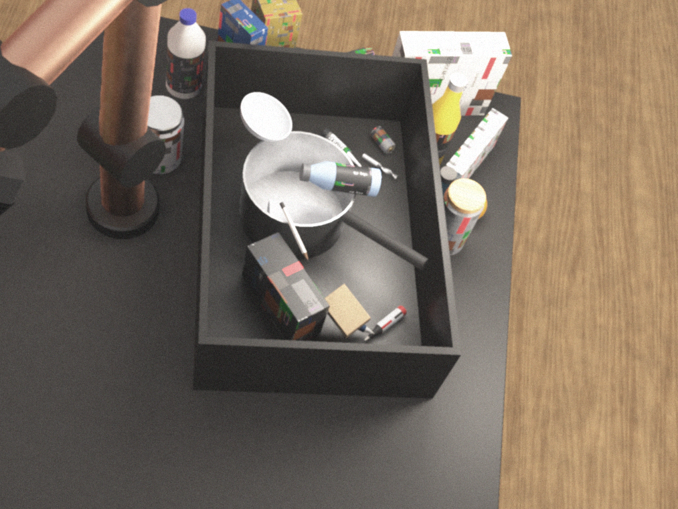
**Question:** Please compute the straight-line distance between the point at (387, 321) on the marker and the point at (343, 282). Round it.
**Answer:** 0.1 metres.

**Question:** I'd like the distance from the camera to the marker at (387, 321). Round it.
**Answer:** 1.7 metres.

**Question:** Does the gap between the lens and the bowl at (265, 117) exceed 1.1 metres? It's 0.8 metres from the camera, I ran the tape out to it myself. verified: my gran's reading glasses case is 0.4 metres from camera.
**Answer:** No.

